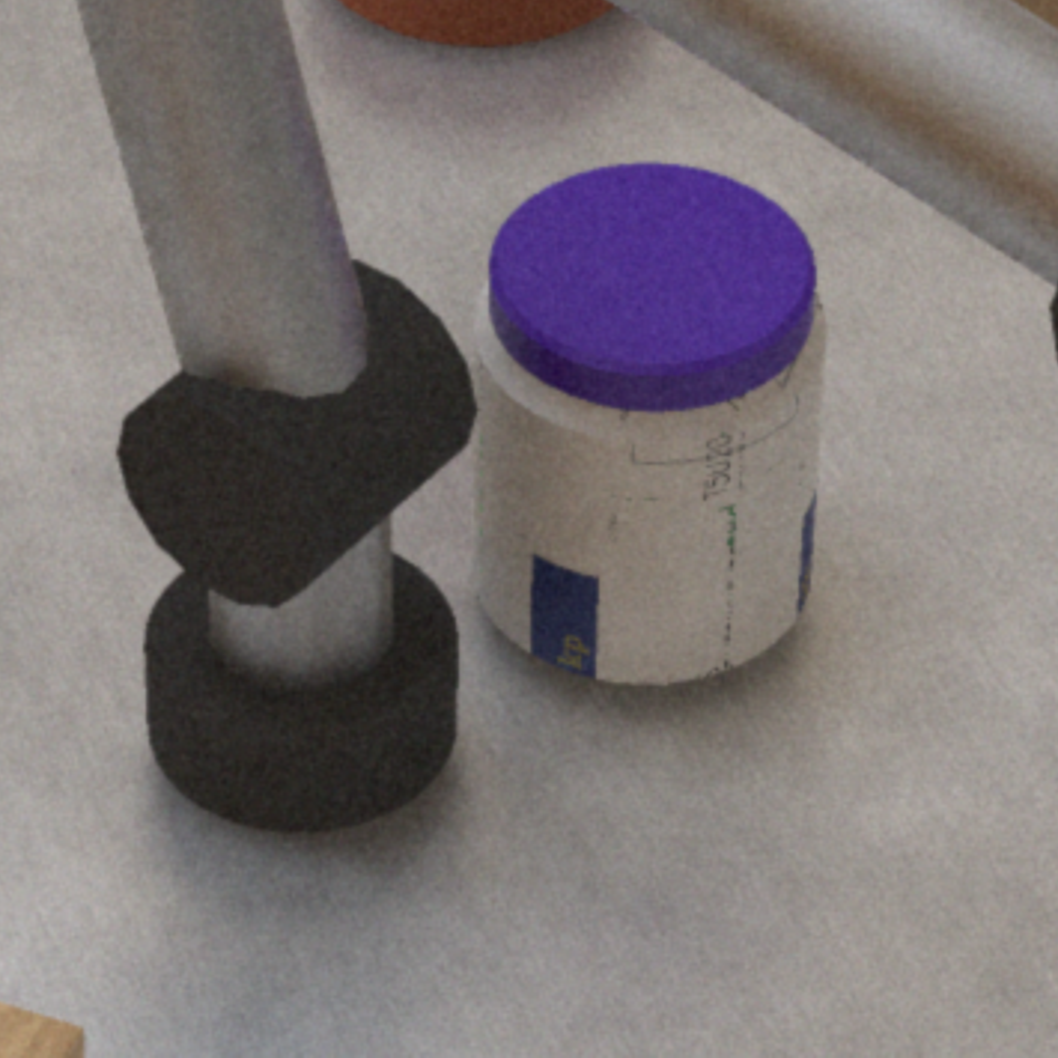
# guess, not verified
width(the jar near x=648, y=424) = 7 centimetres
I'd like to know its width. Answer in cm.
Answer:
8 centimetres
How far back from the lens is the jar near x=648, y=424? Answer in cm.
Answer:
132 centimetres
